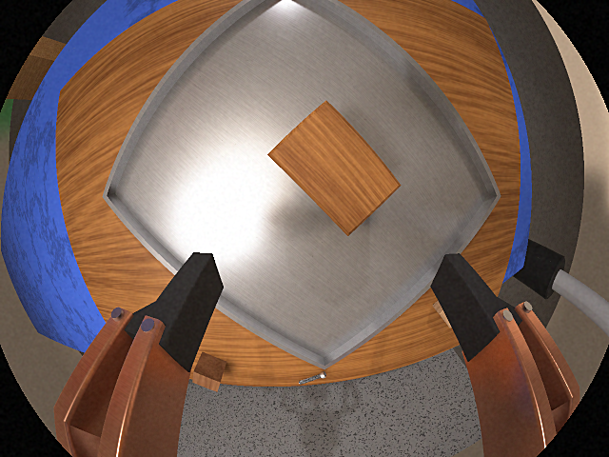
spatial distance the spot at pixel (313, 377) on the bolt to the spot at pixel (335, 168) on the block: 7.9 inches
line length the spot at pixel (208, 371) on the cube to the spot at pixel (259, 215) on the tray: 6.3 inches
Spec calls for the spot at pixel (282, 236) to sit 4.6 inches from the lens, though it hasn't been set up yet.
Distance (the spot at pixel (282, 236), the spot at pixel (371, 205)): 2.6 inches
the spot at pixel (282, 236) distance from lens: 5 inches
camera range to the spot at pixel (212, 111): 4 inches
